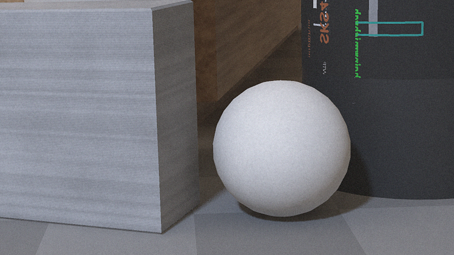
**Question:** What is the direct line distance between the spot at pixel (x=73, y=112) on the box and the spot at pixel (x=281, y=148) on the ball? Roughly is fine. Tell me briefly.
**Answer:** About 6 cm apart.

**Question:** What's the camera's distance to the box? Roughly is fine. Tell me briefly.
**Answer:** Close to 28 cm.

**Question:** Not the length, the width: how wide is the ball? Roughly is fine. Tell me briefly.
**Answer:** About 4 cm.

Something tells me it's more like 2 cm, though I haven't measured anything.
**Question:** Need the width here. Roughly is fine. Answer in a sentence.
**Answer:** I'd put it at 4 cm.

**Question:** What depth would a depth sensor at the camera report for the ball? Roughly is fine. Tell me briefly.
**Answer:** Somewhere near 27 cm.

